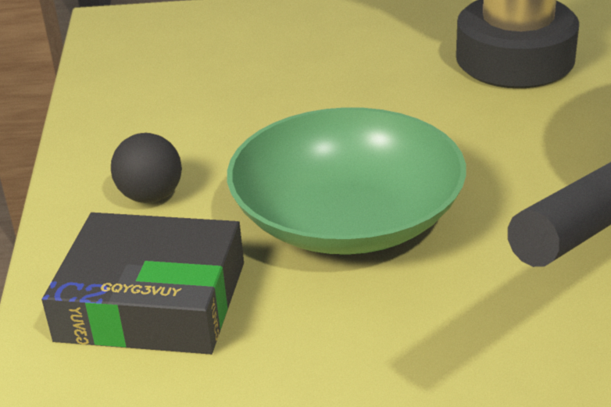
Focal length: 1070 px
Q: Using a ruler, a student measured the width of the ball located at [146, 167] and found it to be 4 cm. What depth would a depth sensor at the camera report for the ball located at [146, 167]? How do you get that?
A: Physical span ≈ 4.0 cm (your figure)
Endpoints: (110, 167), (181, 167)
Apparent span = 181 − 110 = 71 px
Depth = focal length × physical span ÷ apparent span = 1070 × 4.0 ÷ 71 = 60.3 cm
